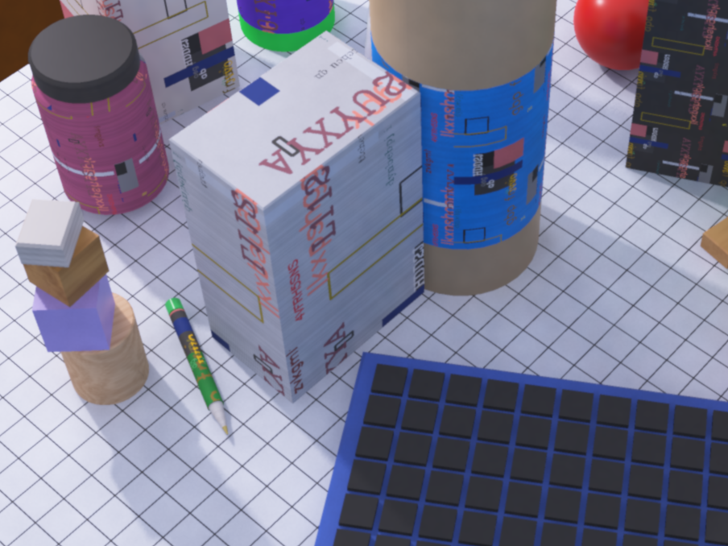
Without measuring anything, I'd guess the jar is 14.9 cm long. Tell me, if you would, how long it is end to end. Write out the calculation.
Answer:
Depth ≈ 78.0 cm
Edges: (70, 17), (130, 210)
Apparent size = sqrt((130 - 70)^2 + (210 - 17)^2) = 202 px
Focal length ≈ 1440 px
Actual size = depth * apparent size / focal length = 78.0 * 202 / 1440 = 10.9 cm
